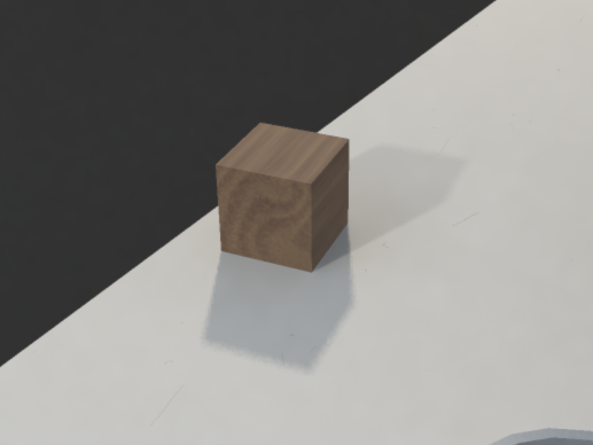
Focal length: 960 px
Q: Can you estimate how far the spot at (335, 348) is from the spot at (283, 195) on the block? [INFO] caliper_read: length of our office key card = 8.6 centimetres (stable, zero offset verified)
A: About 5.2 centimetres.
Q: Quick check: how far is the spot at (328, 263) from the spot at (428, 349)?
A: About 5.3 centimetres.
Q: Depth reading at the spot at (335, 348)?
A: About 28.2 centimetres.
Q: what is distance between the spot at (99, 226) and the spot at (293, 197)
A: About 38 centimetres.
